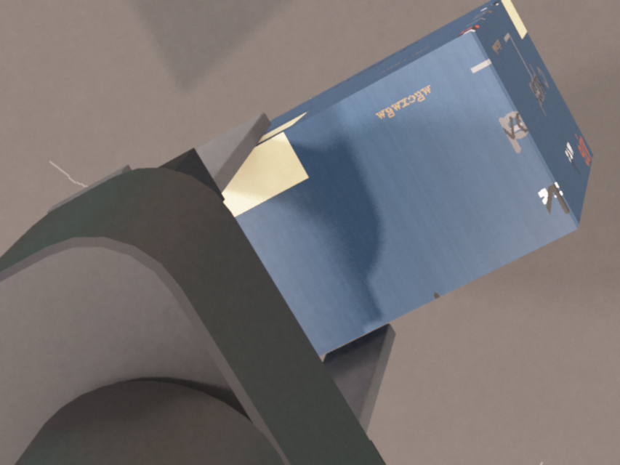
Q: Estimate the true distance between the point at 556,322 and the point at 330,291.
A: 27 centimetres
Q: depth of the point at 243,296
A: 35 centimetres
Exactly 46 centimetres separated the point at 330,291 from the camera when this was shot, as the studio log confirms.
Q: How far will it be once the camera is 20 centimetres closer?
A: 26 centimetres
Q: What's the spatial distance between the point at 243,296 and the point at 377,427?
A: 36 centimetres
